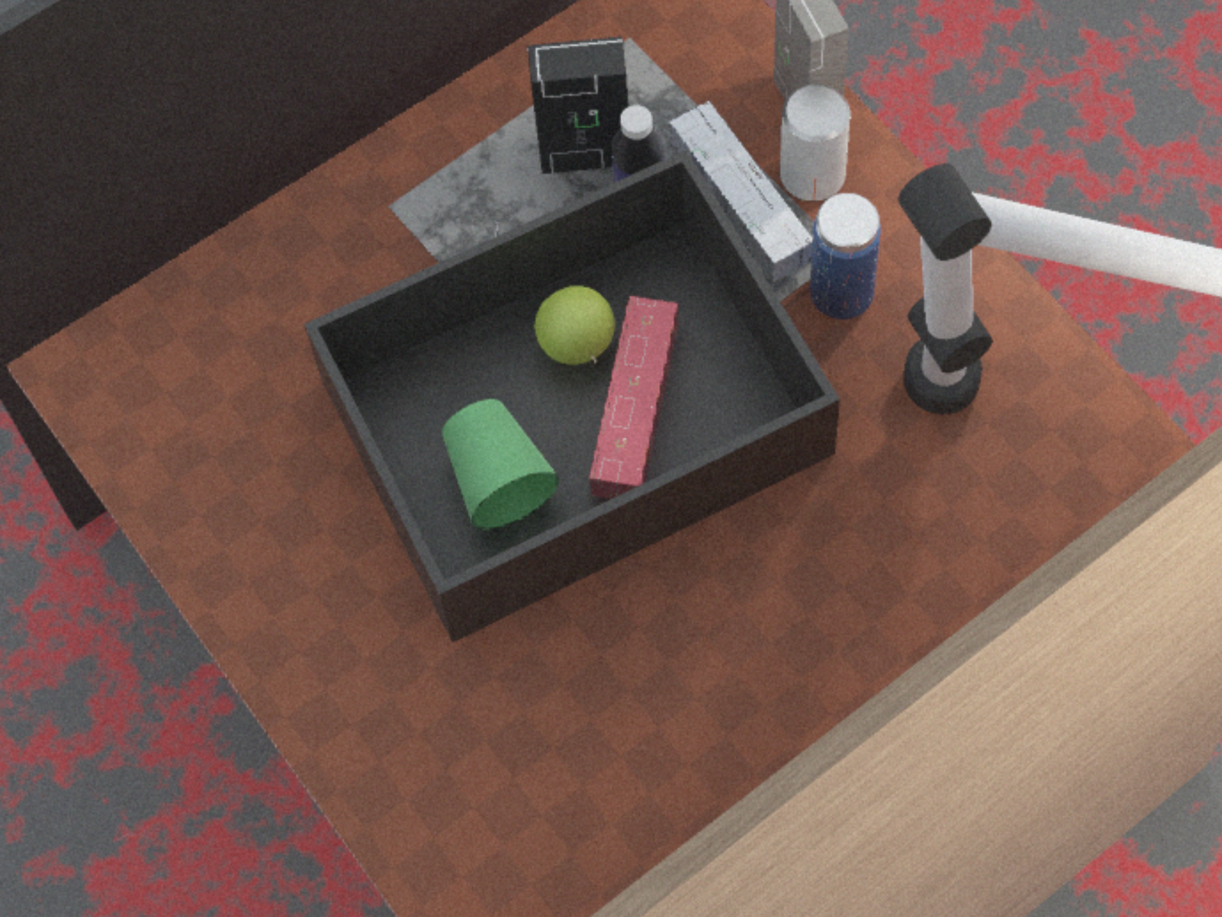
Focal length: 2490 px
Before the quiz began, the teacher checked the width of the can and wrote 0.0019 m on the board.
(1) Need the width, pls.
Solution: That 0.0019 m doesn't fit this picture. I'd estimate 0.06 m.
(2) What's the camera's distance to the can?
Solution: 2.41 m
